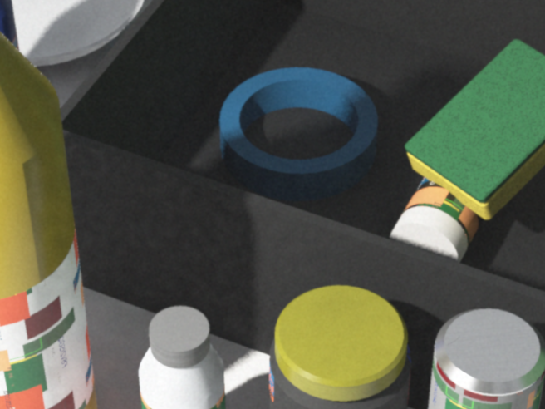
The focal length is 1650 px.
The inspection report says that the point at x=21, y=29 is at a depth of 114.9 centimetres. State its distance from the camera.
You said it's 114.9 centimetres.

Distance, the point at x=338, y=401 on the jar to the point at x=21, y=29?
It comes to 46.2 centimetres.

